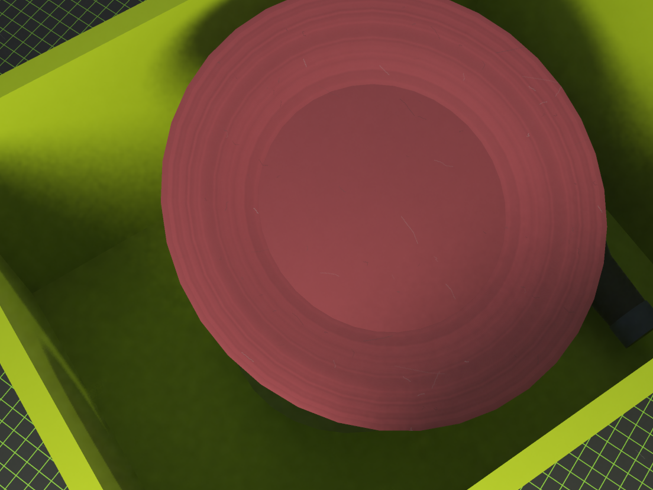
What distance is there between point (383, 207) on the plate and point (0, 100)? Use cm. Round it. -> 20
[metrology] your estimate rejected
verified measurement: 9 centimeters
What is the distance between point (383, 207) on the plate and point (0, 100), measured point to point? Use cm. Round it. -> 9
